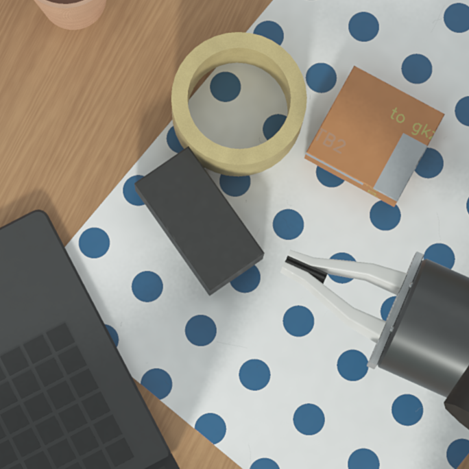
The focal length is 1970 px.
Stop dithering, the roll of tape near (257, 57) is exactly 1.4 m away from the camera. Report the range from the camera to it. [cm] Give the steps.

Distance = 140.0 cm (as stated)
Answer: 140.0 cm
